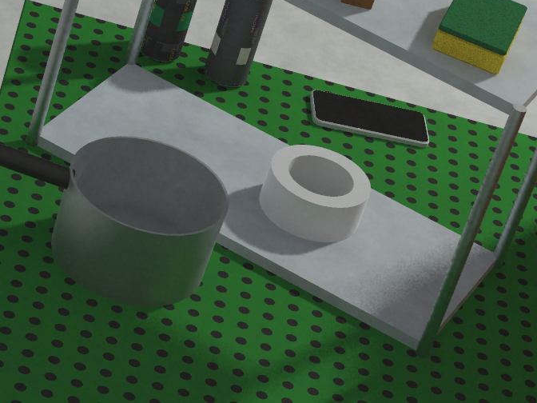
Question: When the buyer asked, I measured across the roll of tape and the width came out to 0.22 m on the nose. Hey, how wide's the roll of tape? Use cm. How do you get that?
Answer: Physical span = 22.0 cm (as stated)
Answer: 22.0 cm
